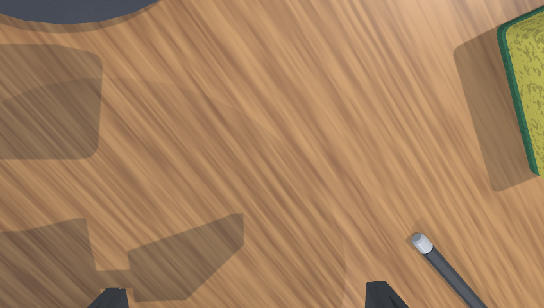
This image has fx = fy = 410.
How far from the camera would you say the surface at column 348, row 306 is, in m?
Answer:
0.223
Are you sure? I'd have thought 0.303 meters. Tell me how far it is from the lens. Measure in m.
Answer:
0.223
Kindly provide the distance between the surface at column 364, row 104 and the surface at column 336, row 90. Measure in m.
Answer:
0.014
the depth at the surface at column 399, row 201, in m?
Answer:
0.201
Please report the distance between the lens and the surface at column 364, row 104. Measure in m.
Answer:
0.183
